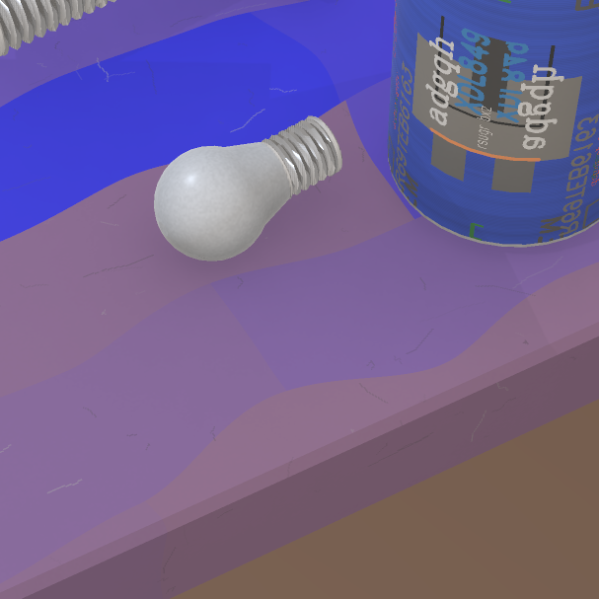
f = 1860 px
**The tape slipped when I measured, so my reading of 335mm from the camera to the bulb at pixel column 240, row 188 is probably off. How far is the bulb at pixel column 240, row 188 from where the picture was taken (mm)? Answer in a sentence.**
It's 381mm away.

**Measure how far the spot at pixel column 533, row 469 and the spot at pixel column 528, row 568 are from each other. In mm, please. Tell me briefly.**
Roughly 66mm in a straight line.

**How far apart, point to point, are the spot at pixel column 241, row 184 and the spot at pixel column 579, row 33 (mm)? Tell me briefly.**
Just about 78mm.

